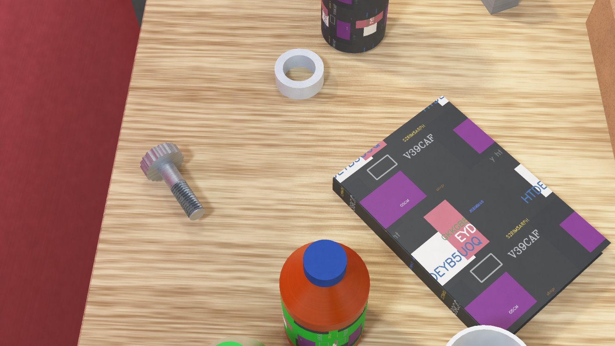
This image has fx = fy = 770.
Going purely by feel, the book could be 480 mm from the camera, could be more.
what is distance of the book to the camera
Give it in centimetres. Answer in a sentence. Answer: The camera is 65.8 centimetres from the book.
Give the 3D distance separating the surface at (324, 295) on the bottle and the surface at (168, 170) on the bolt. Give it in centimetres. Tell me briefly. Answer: Roughly 22.1 centimetres.
